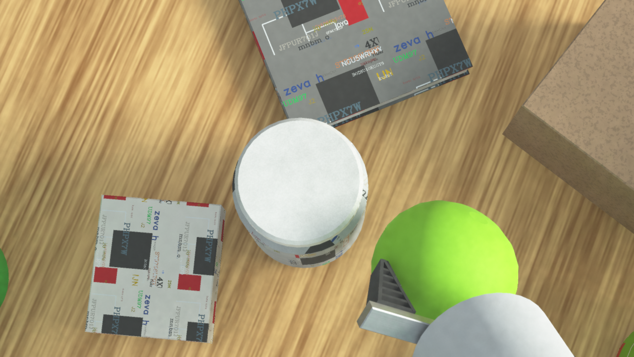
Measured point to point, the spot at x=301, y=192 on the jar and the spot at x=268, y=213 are 2.1cm apart.
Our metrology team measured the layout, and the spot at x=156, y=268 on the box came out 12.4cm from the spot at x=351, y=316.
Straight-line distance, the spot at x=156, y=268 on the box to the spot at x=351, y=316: 12.4cm.
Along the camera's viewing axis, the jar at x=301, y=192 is 58.5cm out.
